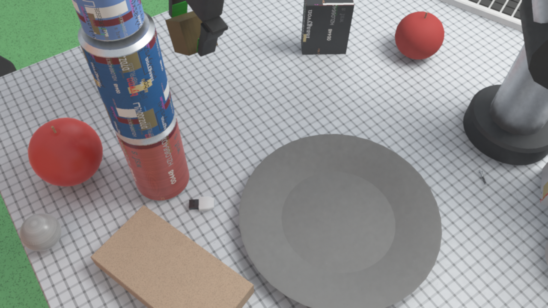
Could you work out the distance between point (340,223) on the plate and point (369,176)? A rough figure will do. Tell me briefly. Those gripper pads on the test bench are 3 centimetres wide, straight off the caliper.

I get 8 centimetres.

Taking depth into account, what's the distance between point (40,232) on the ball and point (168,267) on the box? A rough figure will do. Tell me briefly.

Close to 15 centimetres.

